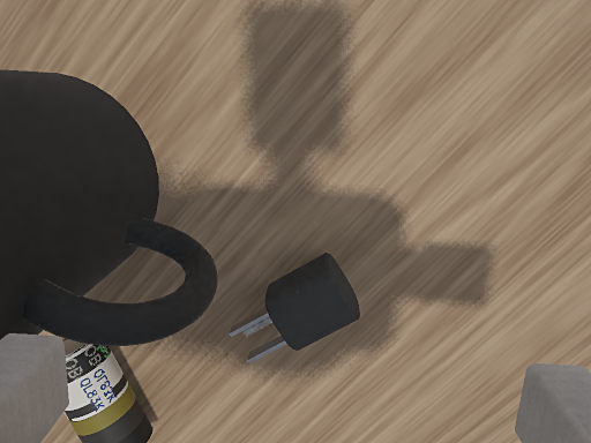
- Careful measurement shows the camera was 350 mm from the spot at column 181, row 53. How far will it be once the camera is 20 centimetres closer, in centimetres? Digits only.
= 15
